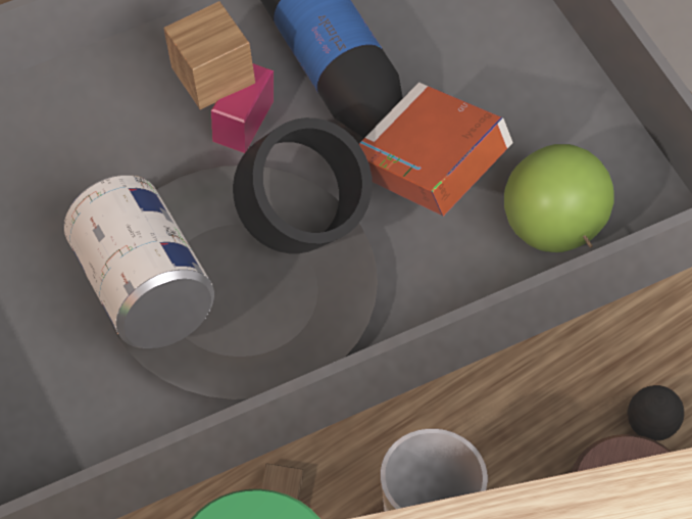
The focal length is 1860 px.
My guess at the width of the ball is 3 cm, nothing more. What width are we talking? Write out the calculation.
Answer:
Depth ≈ 131.2 cm
Edges: (630, 403), (682, 421)
Size in the image = sqrt((682 - 630)^2 + (421 - 403)^2) = 55 px
Actual size = depth * size in the image / focal length = 131.2 * 55 / 1860 = 3.9 cm
